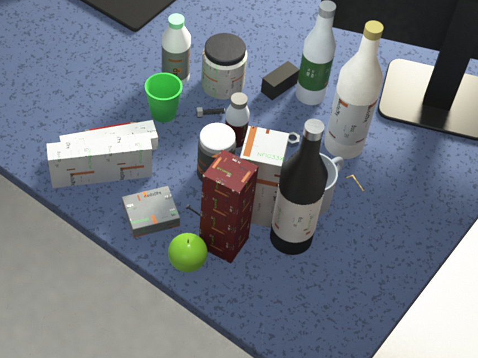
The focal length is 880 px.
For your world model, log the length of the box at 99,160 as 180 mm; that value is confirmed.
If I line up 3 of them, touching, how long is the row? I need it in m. 0.54 metres
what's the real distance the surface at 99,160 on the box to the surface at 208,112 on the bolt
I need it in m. 0.26 metres
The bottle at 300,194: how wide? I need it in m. 0.07 metres
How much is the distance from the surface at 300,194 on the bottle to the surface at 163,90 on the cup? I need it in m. 0.43 metres
